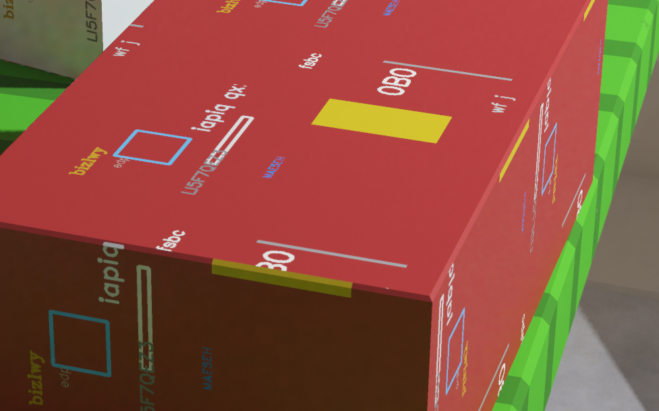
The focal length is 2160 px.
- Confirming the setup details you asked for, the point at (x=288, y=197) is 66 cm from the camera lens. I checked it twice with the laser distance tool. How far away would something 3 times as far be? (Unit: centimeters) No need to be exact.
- Going by the figure you gave, it's 198 cm.
